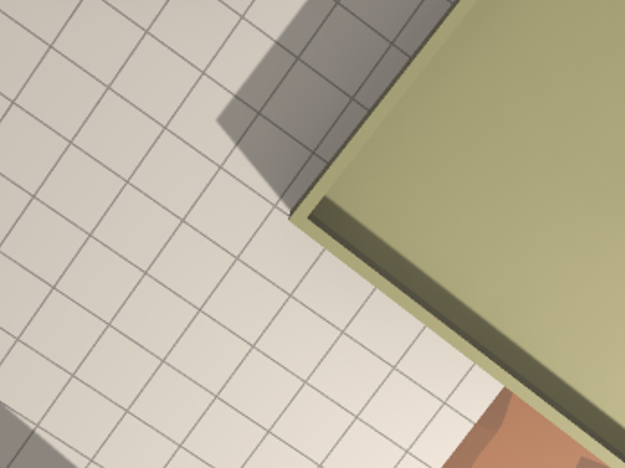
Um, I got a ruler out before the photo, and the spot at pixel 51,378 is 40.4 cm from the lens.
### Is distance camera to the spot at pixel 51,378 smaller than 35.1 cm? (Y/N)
N

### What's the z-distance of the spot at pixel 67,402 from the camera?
It's 40.5 cm away.

